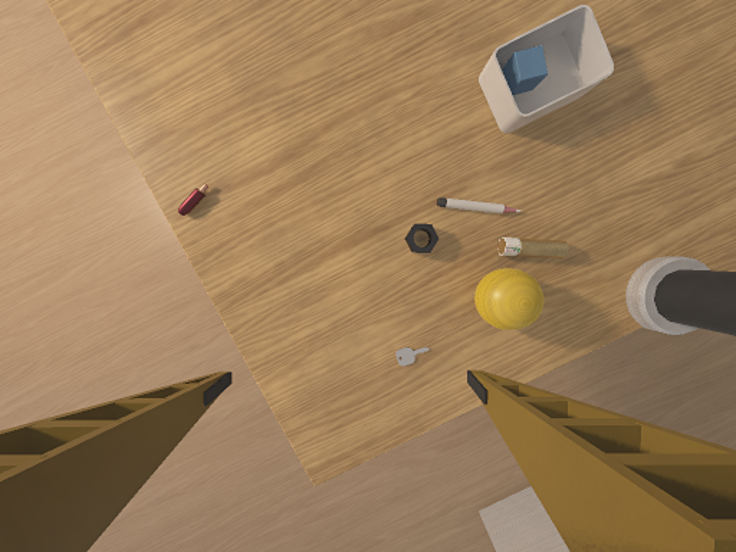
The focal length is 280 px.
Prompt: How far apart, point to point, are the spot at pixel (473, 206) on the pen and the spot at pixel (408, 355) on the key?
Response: ~19.1 centimeters

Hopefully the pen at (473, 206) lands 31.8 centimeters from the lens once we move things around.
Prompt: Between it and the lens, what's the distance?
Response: ~32 centimeters

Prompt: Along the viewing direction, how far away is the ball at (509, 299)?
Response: ~27.3 centimeters

